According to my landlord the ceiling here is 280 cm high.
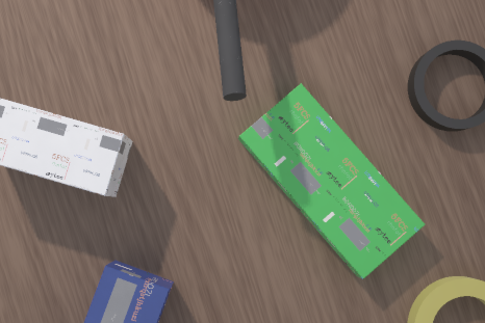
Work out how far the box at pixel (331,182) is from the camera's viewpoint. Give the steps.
Real size ≈ 8.9 cm
Opposite edges: (298, 209), (362, 154)
Apparent size = √((362 - 298)² + (209 - 154)²) = 84 px
Focal length ≈ 670 px
Distance from the camera = focal length · real size / apparent size = 670 · 8.9 / 84 = 71.0 cm
